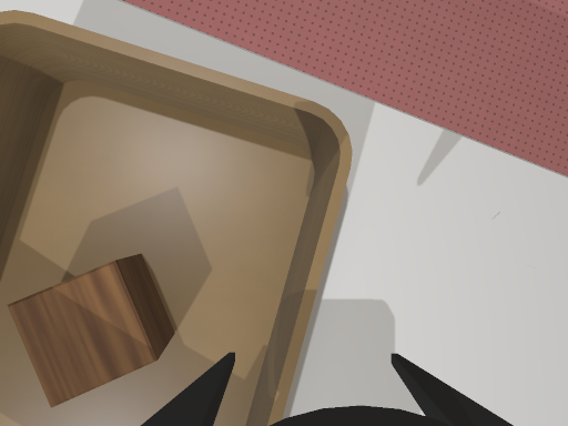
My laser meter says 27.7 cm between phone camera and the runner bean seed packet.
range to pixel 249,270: 25.7 cm
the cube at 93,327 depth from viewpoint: 19.5 cm
